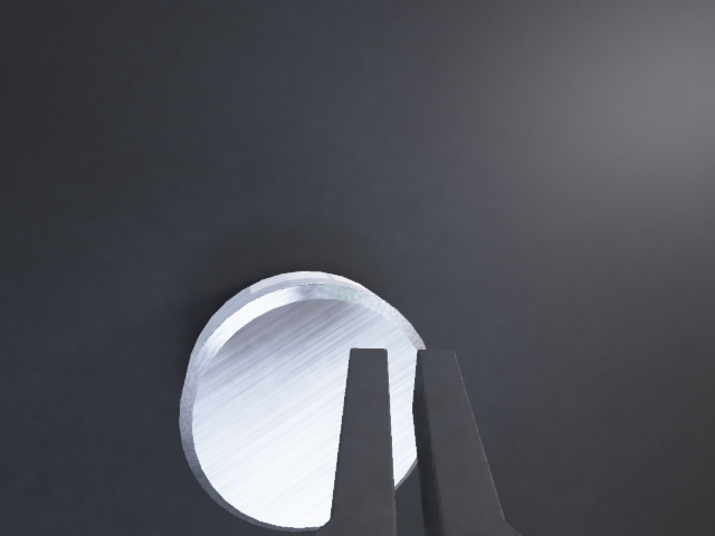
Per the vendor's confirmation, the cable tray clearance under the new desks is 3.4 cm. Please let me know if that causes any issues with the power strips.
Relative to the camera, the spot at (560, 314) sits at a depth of 22.6 cm.
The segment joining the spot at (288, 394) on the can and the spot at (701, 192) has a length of 20.3 cm.
